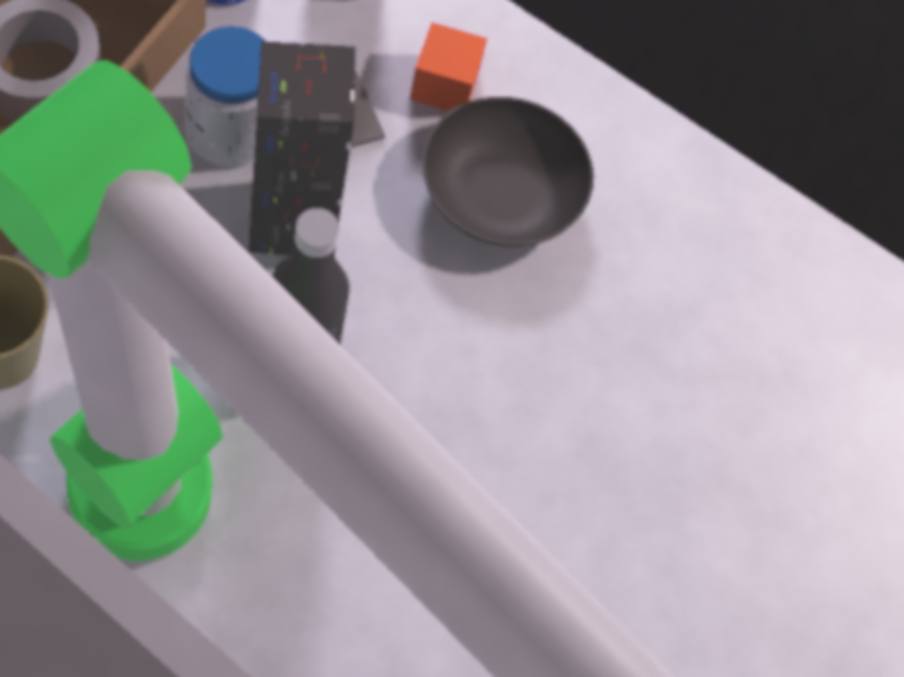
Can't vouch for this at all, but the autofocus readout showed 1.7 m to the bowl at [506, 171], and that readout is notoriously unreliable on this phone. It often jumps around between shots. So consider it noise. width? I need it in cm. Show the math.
Distance ≈ 148.5 cm
Opposite edges: (422, 171), (593, 171)
Apparent size = 593 - 422 = 171 px
Focal length ≈ 1730 px
True size = distance · apparent size / focal length = 148.5 · 171 / 1730 = 14.7 cm
